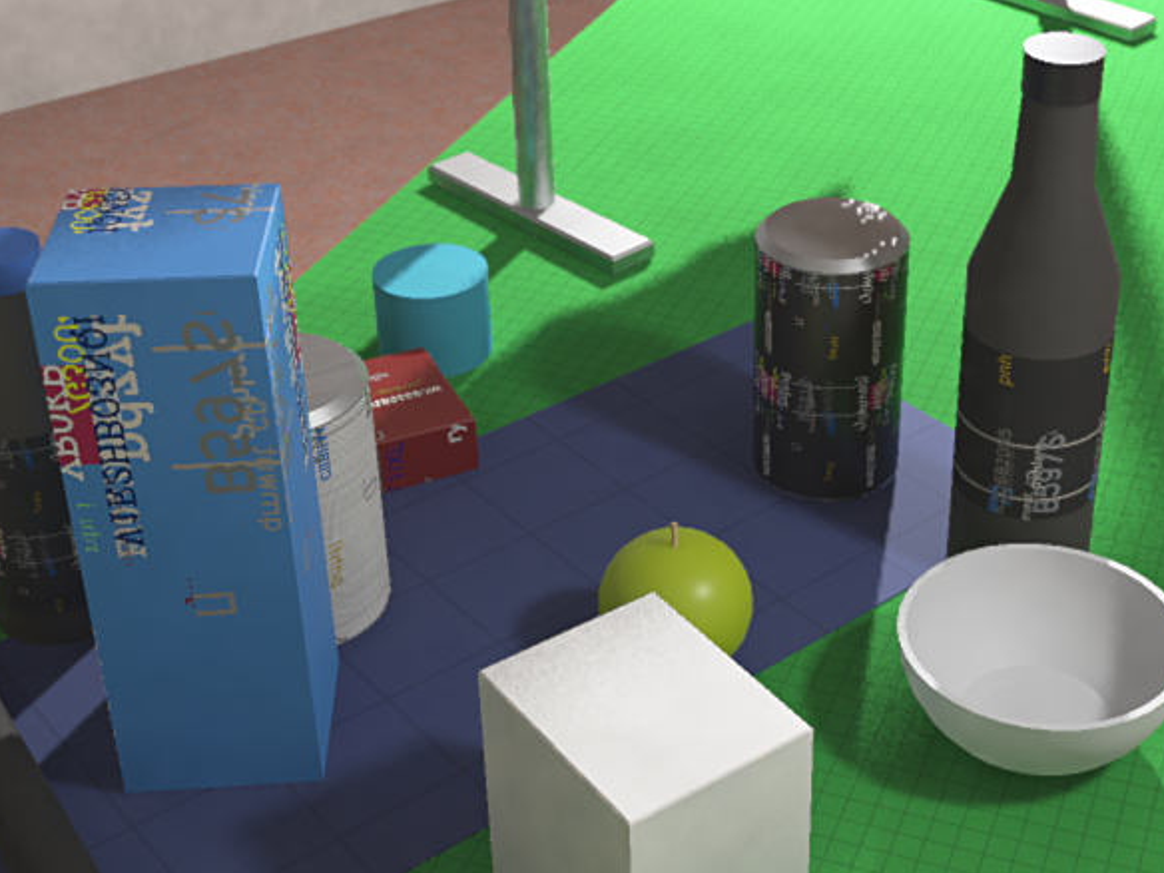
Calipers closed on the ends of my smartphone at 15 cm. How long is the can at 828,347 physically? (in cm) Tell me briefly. It's 13.2 cm long.
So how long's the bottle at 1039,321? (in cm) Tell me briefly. 20.8 cm end to end.
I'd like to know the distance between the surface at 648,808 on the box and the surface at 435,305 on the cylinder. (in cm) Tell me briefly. roughly 40.9 cm
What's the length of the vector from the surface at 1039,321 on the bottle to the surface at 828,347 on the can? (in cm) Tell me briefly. About 11.1 cm.
